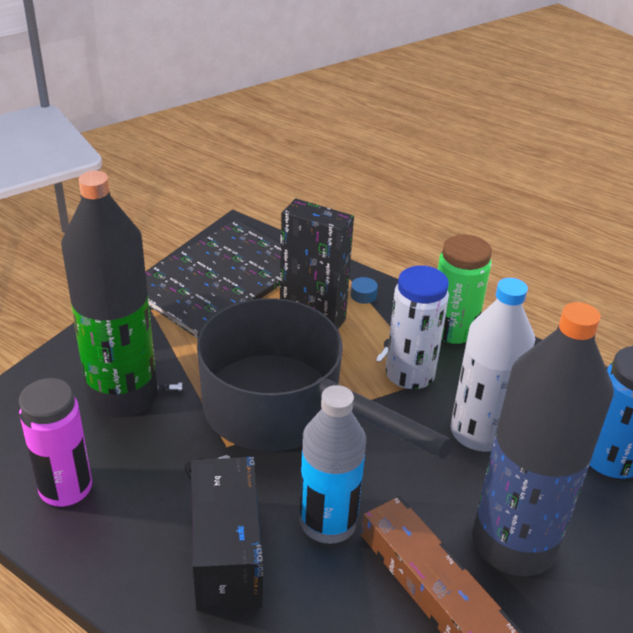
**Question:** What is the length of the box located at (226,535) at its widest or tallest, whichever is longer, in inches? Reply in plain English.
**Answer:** The overall length of the box located at (226,535) works out to 5.9 in.

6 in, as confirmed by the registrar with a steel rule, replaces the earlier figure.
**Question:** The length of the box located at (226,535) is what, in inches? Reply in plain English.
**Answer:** The overall length of the box located at (226,535) works out to 6 in.

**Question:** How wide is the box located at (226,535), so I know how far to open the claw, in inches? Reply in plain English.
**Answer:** The width of the box located at (226,535) is 2.6 in.

